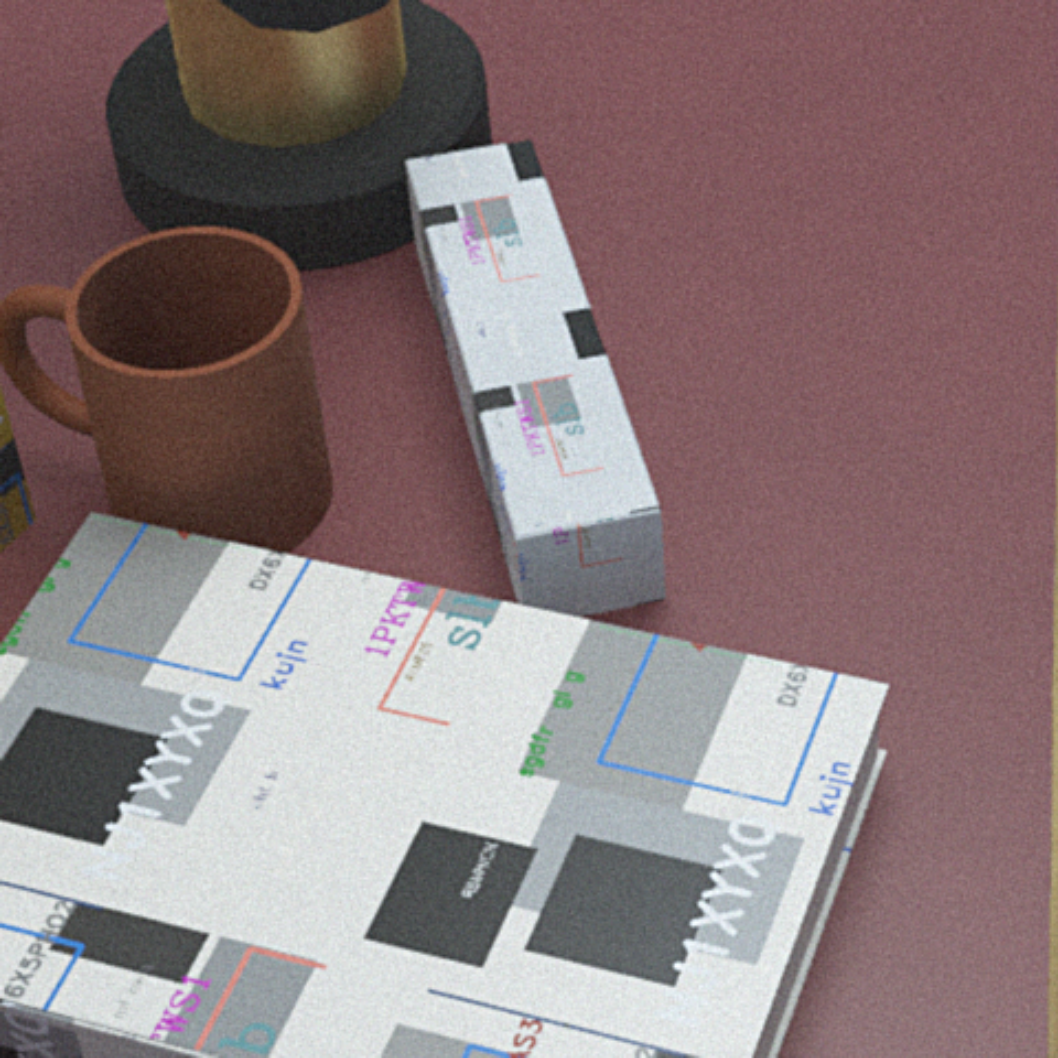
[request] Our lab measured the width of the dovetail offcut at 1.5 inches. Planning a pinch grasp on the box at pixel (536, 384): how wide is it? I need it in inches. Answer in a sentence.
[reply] Measured across, the box at pixel (536, 384) comes to 1.8 inches.
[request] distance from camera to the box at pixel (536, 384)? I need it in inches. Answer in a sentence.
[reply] The box at pixel (536, 384) is at a depth of 33.4 inches.
